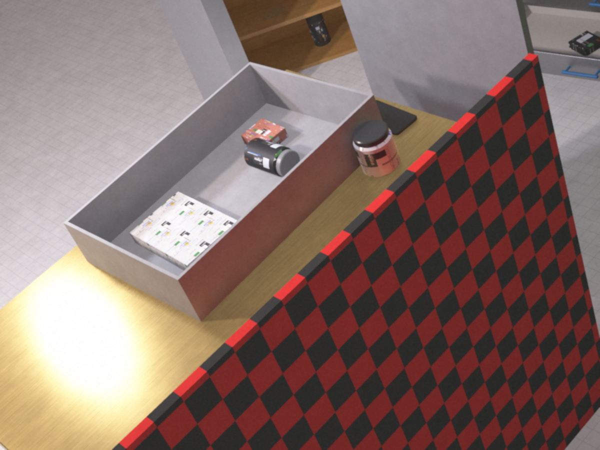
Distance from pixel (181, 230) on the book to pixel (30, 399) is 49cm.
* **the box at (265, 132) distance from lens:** 261cm
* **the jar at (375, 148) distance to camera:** 234cm
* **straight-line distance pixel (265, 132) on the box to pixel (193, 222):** 32cm
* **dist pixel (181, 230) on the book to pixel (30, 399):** 49cm
